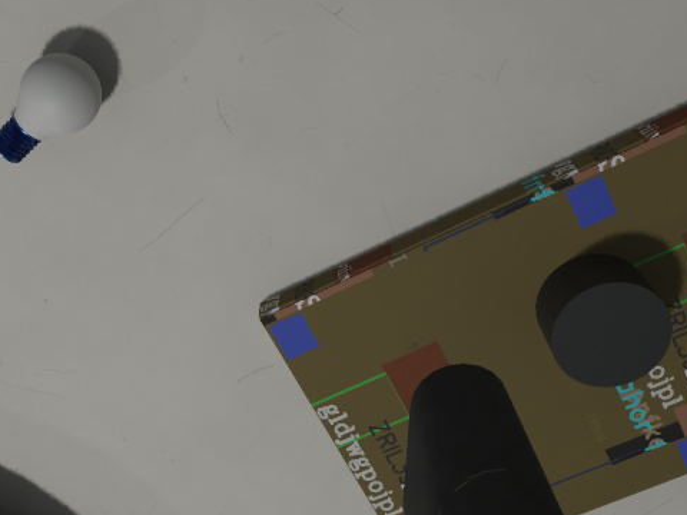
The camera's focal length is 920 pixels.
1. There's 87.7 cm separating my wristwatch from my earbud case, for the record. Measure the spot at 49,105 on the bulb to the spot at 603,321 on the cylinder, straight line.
around 18.4 cm
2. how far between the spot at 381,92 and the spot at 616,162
around 7.8 cm
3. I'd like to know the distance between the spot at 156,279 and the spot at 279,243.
around 4.6 cm
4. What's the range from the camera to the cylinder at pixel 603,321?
around 29.5 cm
